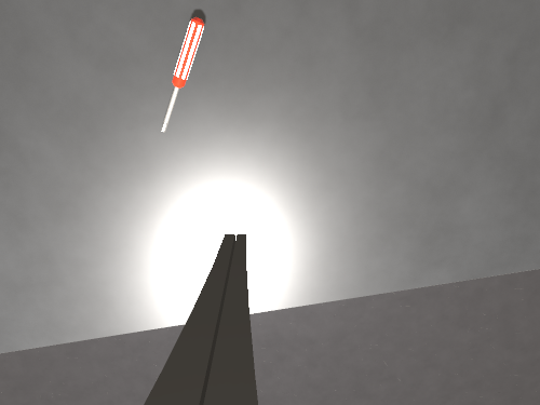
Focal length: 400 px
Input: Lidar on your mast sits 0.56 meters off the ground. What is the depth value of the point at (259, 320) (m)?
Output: 1.272 meters
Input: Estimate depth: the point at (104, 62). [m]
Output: 0.378 meters
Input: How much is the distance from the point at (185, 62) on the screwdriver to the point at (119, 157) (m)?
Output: 0.124 meters
